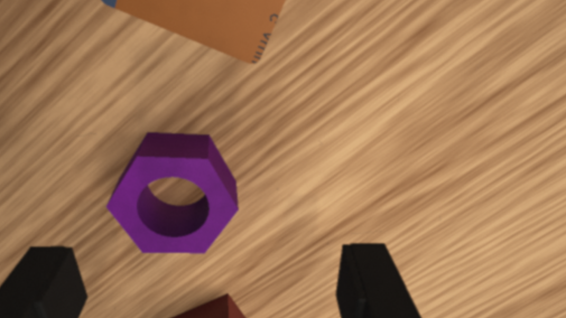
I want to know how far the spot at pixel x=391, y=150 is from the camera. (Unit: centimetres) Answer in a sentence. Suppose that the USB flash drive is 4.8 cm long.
The distance from the camera to the spot at pixel x=391, y=150 is 15.8 cm.
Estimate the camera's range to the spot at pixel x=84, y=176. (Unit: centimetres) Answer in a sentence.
The depth of the spot at pixel x=84, y=176 is 14.3 cm.
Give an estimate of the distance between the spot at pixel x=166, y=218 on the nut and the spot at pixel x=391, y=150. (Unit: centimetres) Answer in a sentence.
Between the spot at pixel x=166, y=218 on the nut and the spot at pixel x=391, y=150, the distance is 9 cm.
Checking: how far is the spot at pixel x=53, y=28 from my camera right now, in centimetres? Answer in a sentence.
The distance from the camera to the spot at pixel x=53, y=28 is 11.9 cm.
